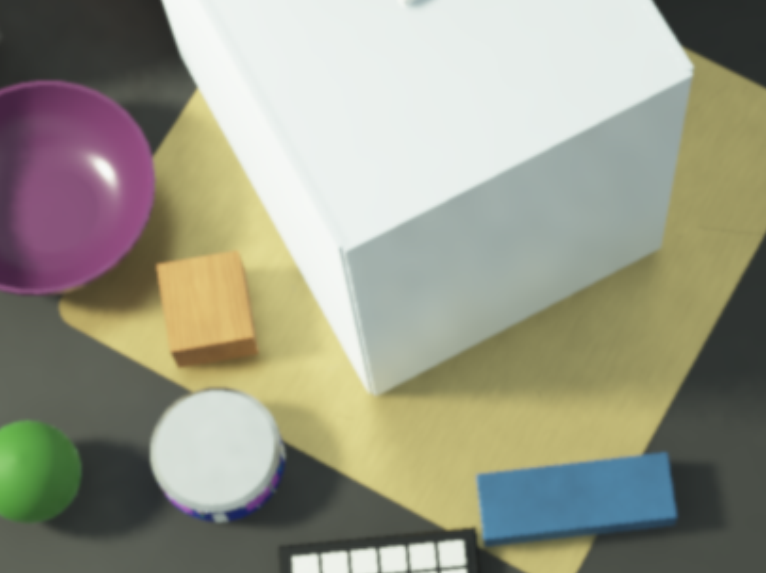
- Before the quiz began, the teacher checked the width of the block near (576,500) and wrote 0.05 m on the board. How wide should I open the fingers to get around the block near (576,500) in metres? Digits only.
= 0.05
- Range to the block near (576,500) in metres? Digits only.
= 1.53
